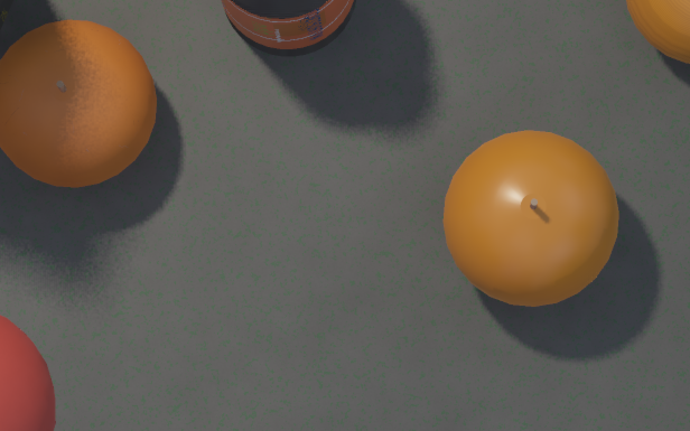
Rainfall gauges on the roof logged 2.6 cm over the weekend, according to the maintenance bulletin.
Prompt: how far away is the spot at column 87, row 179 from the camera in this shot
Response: 115.3 cm.

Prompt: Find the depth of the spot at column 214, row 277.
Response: 118.2 cm.

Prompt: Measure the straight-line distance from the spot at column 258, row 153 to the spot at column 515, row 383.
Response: 13.2 cm.

